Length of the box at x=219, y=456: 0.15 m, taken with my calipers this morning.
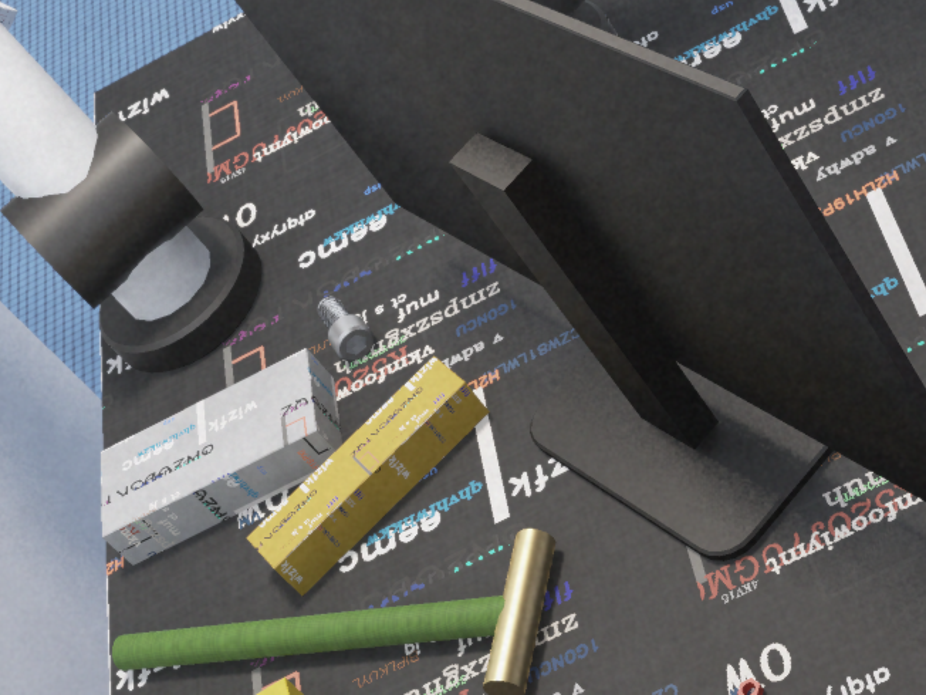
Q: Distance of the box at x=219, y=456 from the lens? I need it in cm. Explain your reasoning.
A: Physical span = 15.0 cm (given)
Edge pixels: (103, 516), (336, 398)
Span in the image = sqrt((336 - 103)^2 + (516 - 398)^2) = 261 px
Focal length ≈ 2190 px
Distance from the camera = focal length * physical span / span in the image = 2190 * 15.0 / 261 = 125.9 cm
